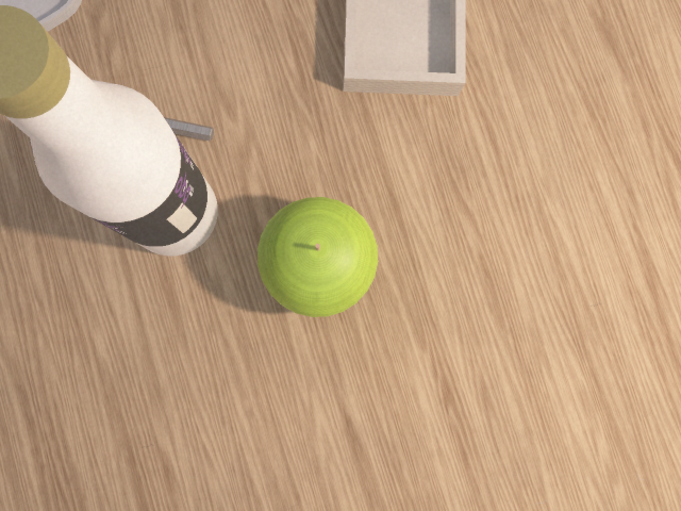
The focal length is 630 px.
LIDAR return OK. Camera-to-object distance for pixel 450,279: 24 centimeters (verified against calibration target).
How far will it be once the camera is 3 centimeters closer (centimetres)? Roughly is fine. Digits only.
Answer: 21
